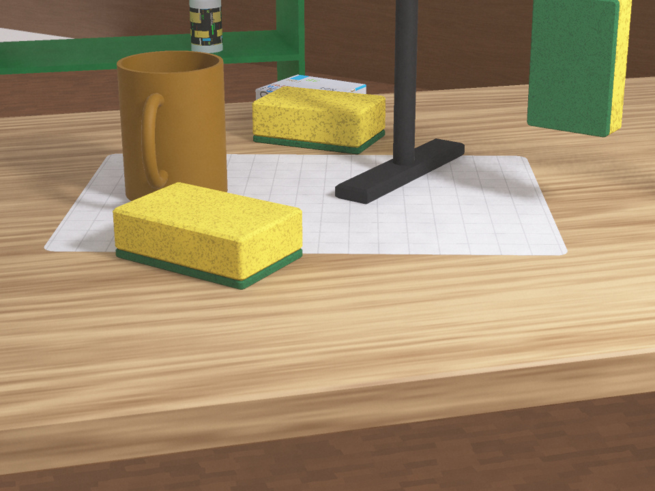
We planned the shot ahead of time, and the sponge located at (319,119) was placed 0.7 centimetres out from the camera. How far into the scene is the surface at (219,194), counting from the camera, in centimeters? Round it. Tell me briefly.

Around 83 centimetres.

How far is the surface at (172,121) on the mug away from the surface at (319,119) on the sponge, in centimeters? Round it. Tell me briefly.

Roughly 19 centimetres in a straight line.

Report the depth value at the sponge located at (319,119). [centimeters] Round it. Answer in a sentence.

Roughly 105 centimetres. The 0.7 centimetres figure must have the wrong number or unit.

